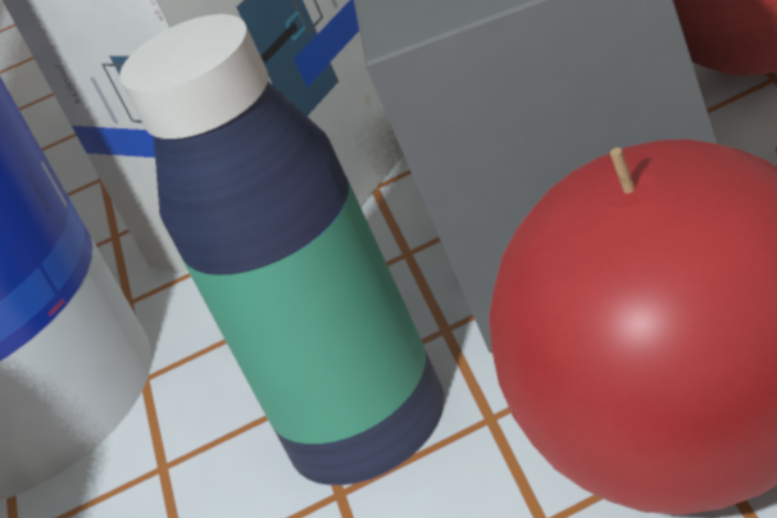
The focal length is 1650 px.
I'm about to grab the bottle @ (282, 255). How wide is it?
0.041 m

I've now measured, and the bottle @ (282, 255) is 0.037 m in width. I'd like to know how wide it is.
0.037 m

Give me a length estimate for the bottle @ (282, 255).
0.109 m

